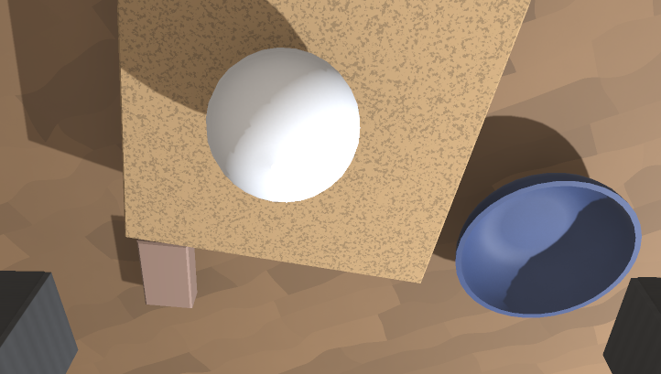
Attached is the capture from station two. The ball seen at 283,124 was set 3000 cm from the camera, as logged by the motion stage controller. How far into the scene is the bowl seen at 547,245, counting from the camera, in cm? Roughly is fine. 33 cm
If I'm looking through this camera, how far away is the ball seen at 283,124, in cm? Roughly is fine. Roughly 18 cm. The 3000 cm figure must have the wrong number or unit.
